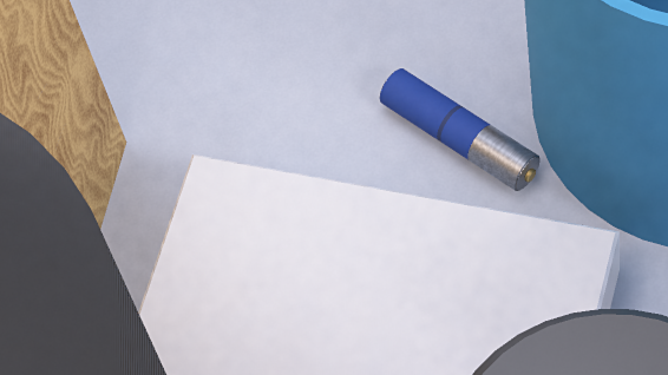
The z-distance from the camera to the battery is 544 millimetres.
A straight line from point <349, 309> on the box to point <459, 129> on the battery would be 61 millimetres long.
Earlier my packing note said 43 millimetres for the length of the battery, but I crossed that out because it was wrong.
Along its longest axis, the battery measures 46 millimetres.
